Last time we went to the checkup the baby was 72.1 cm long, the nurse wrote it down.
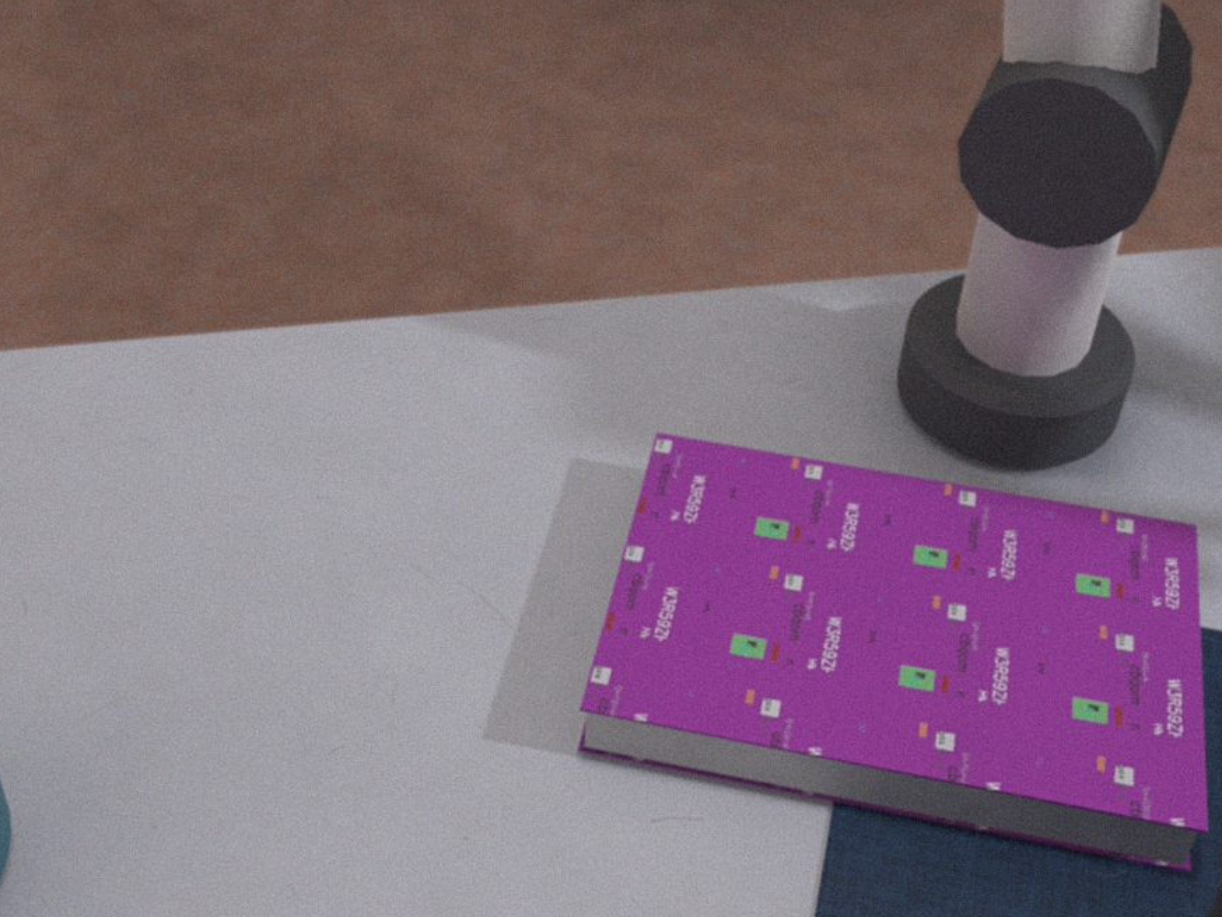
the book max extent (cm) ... 19.9
